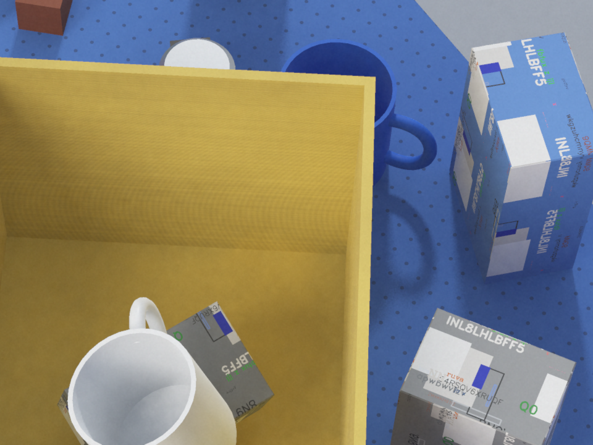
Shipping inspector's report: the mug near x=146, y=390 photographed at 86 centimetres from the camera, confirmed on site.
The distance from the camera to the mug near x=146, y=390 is 86 centimetres.
